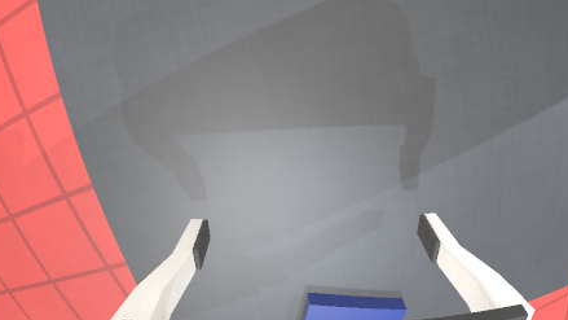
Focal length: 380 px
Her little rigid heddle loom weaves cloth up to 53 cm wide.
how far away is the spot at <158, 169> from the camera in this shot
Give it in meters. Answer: 0.166
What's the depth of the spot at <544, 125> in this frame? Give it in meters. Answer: 0.162
